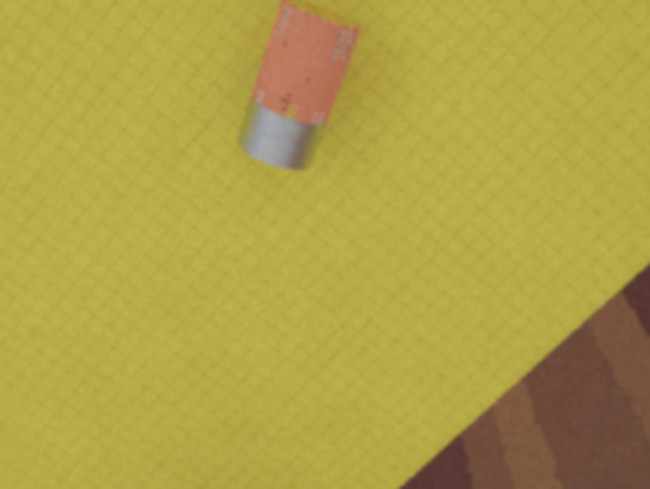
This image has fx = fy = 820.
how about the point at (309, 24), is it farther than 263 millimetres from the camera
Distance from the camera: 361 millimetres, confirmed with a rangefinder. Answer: yes
